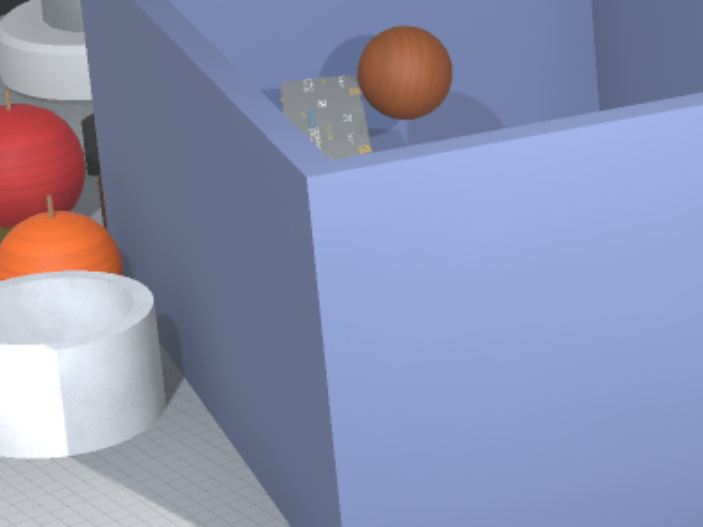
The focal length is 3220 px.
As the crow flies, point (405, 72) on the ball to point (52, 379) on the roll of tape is 22cm.
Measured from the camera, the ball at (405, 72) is 144cm away.
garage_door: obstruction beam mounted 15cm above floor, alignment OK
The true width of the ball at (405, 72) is 4cm.
